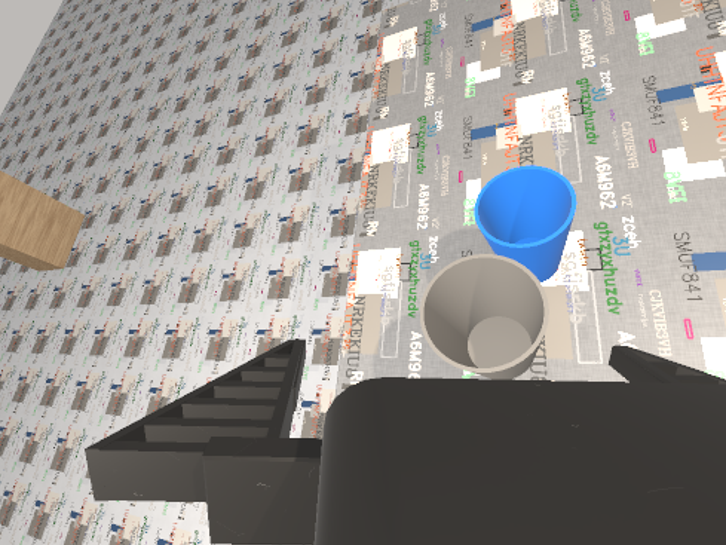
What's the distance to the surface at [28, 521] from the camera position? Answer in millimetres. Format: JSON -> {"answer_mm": 1655}
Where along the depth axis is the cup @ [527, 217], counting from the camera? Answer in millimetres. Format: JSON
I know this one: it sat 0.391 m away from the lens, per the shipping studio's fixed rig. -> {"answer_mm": 391}
